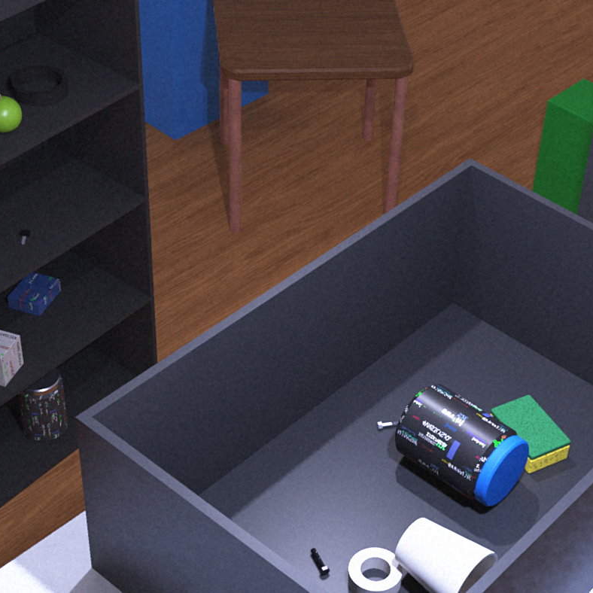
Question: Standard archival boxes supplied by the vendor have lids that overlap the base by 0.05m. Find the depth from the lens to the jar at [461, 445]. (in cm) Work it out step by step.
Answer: Actual size: about 8.8 cm
Edge pixels: (438, 478), (483, 410)
Apparent size = sqrt((483 - 438)^2 + (478 - 410)^2) = 82 px
Focal length: about 1380 px
Depth = focal length * actual size / apparent size = 1380 * 8.8 / 82 = 148.1 cm
